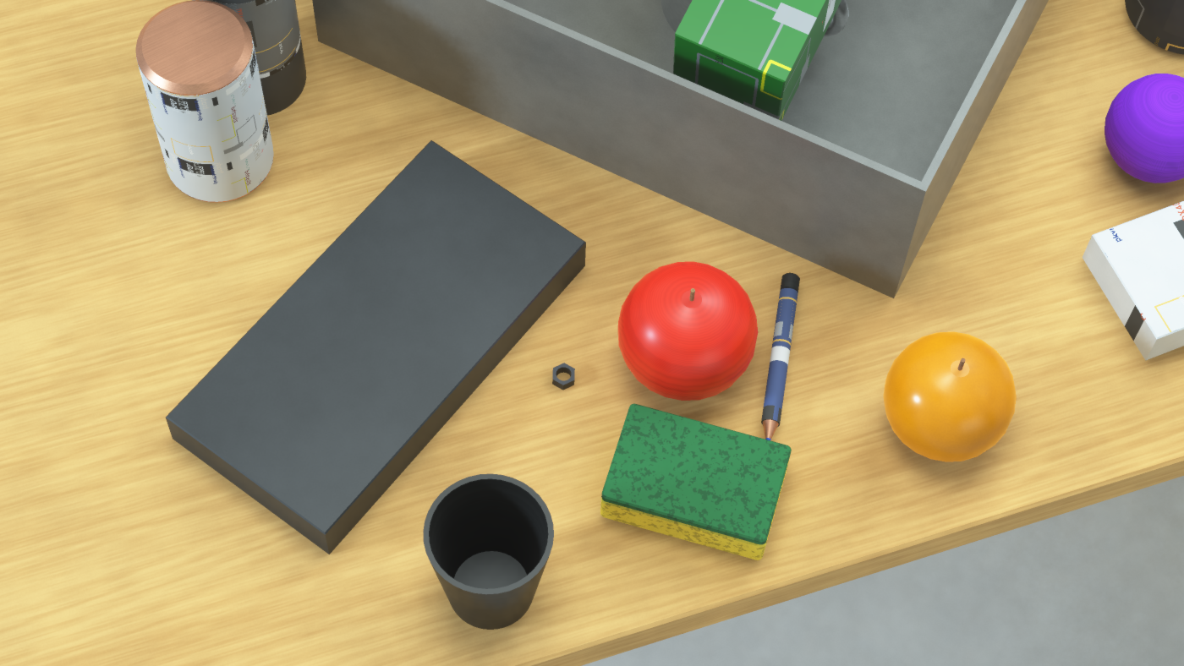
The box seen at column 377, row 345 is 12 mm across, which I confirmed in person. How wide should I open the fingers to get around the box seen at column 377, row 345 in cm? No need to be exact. Roughly 12 centimeters. The 12 mm figure must have the wrong number or unit.
